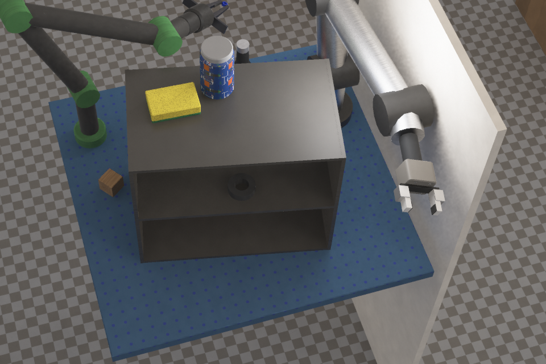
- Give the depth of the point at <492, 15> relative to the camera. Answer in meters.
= 4.16
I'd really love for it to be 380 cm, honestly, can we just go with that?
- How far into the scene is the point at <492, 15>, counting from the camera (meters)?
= 4.16
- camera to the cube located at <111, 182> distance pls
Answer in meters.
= 2.55
